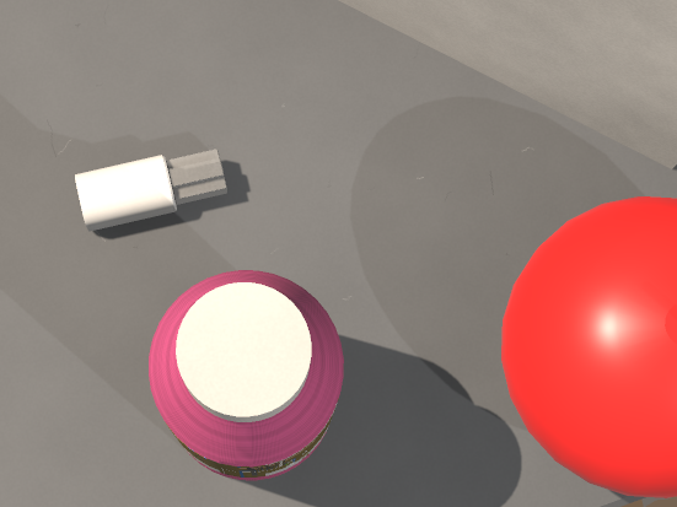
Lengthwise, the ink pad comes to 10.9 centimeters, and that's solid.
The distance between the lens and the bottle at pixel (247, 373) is 34.8 centimeters.
